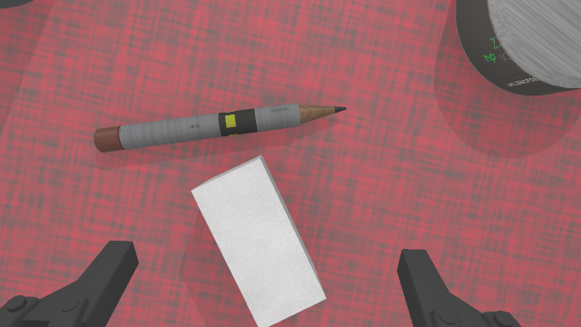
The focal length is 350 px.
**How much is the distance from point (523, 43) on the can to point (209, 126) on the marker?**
As the crow flies, point (523, 43) on the can to point (209, 126) on the marker is 5.6 in.

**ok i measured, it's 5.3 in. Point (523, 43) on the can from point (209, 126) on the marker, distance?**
Point (523, 43) on the can and point (209, 126) on the marker are 5.3 in apart.

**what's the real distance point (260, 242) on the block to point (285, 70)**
Measured point to point, point (260, 242) on the block and point (285, 70) are 3.3 in apart.

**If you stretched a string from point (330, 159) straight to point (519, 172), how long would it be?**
The distance from point (330, 159) to point (519, 172) is 3.8 in.

